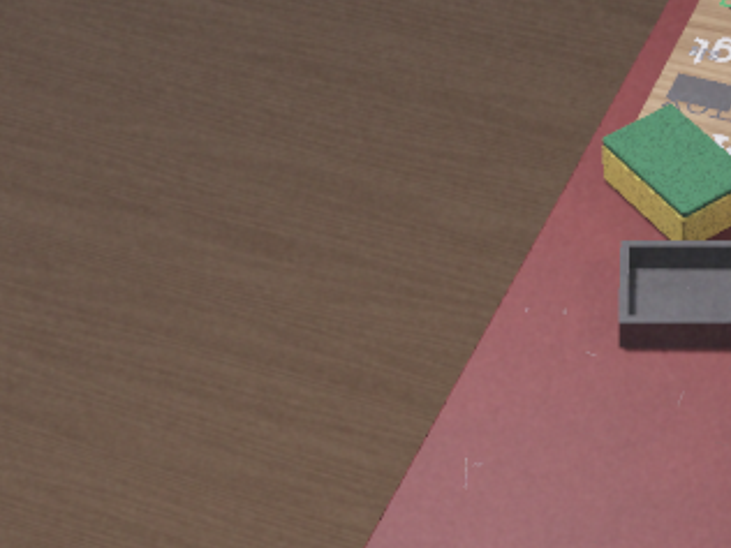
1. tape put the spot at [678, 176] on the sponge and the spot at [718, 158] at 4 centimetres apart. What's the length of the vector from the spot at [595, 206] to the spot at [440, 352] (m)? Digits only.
1.46
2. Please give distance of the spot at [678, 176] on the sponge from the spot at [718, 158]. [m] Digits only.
0.04
